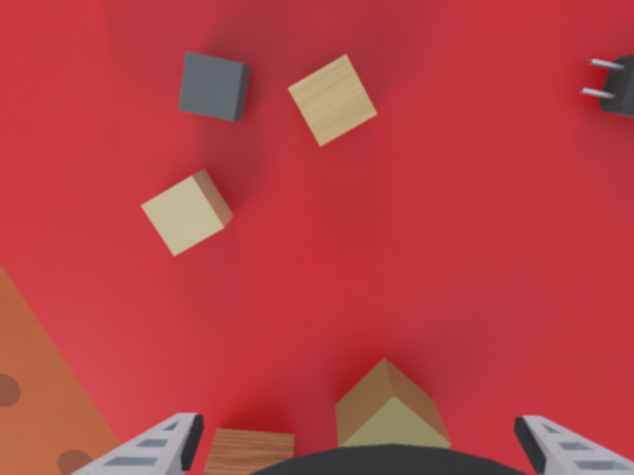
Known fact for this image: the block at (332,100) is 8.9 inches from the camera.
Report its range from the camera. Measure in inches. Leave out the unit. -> 8.9
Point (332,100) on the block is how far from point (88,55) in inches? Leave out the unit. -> 4.7
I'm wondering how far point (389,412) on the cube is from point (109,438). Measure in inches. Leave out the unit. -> 6.4
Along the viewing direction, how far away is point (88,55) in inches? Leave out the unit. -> 9.8
